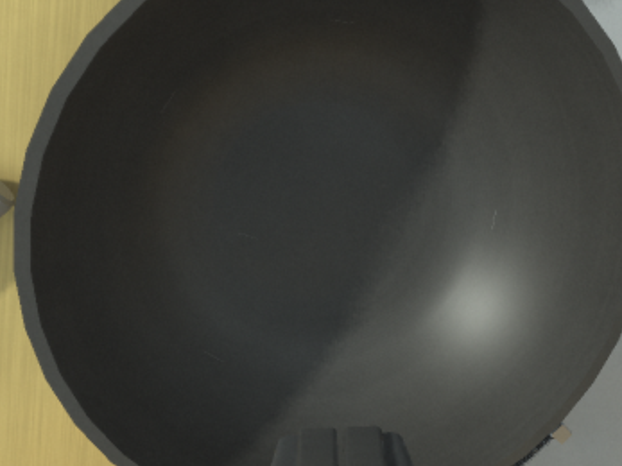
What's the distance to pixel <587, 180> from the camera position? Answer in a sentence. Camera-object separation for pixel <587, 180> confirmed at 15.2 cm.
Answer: The camera sees pixel <587, 180> at a depth of 15.2 cm.
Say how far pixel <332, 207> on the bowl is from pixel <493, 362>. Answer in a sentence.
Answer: A string stretched from pixel <332, 207> on the bowl to pixel <493, 362> would measure 5 cm.
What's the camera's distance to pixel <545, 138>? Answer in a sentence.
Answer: In camera coordinates, pixel <545, 138> has a depth of 15.6 cm.
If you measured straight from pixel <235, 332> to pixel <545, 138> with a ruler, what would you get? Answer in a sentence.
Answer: Measured in 3D, the distance from pixel <235, 332> to pixel <545, 138> is 8 cm.
